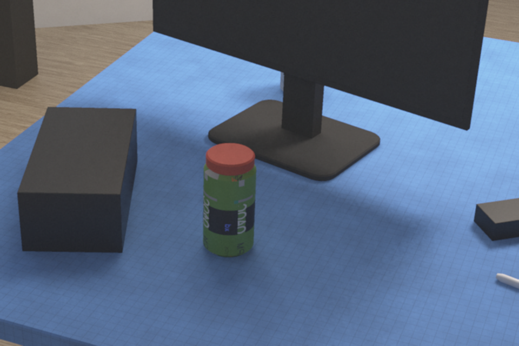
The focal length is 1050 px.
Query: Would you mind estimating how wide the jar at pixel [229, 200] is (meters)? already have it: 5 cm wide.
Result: 0.05 meters.
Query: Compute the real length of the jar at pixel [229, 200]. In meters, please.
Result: 0.11 meters.
